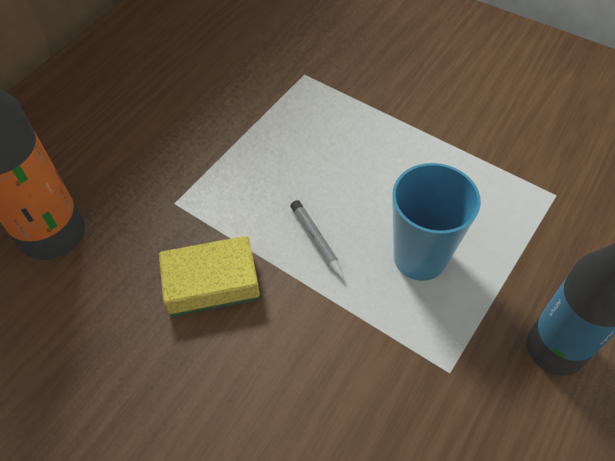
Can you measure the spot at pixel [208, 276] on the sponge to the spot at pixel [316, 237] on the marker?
I'd say 13 cm.
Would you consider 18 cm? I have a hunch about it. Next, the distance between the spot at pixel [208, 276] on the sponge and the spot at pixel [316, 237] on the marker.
Looks like 13 cm.
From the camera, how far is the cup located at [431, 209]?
Looks like 66.7 cm.
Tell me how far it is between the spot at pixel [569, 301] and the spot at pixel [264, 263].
The distance is about 31.7 cm.
